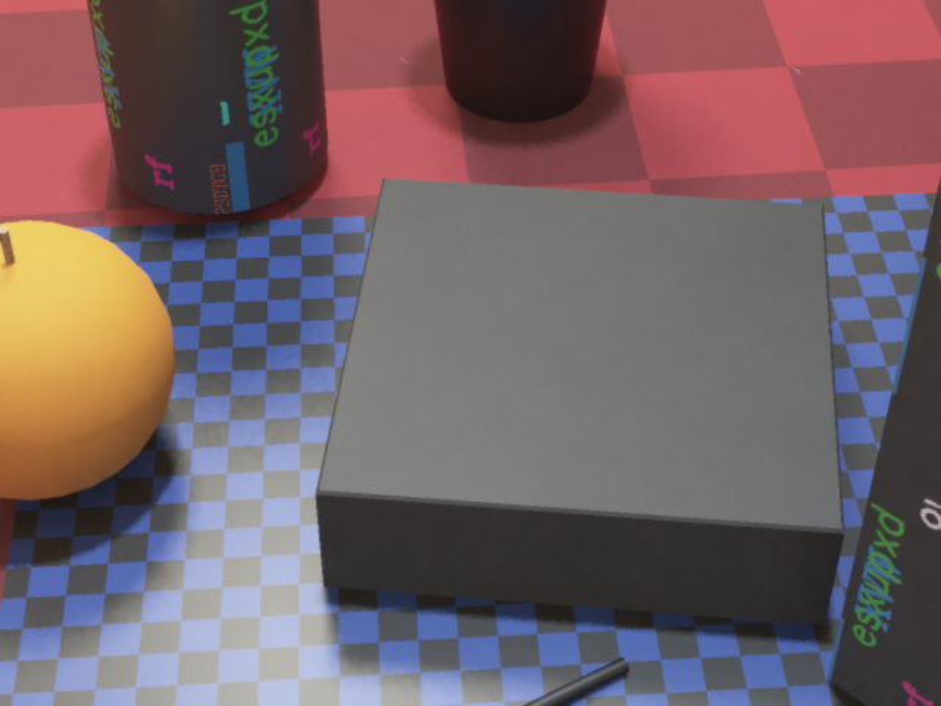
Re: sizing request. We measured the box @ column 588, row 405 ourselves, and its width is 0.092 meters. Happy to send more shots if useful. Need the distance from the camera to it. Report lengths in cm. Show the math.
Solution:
Physical size ≈ 9.2 cm, as given
Edges: (340, 378), (837, 416)
Apparent size = sqrt((837 - 340)^2 + (416 - 378)^2) = 498 px
Focal length ≈ 1830 px
Distance = focal length * physical size / apparent size = 1830 * 9.2 / 498 = 33.8 cm
